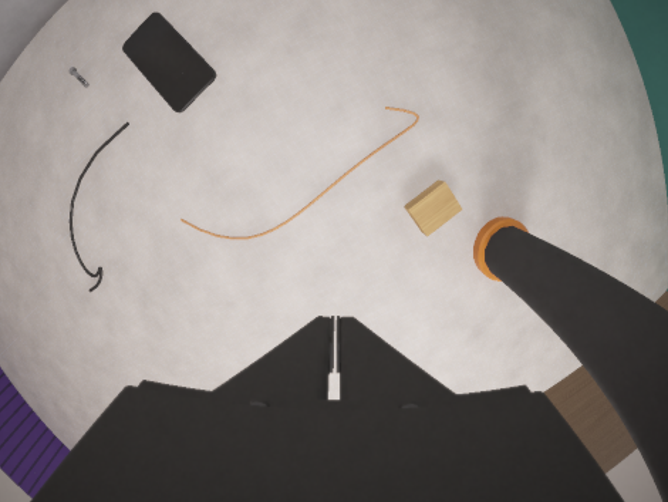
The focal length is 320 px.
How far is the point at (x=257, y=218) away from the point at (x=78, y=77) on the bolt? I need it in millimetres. 354 millimeters
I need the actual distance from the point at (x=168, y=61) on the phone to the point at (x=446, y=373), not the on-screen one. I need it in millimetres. 614 millimeters
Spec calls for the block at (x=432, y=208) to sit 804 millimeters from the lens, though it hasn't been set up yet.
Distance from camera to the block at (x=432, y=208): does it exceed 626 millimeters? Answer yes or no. no
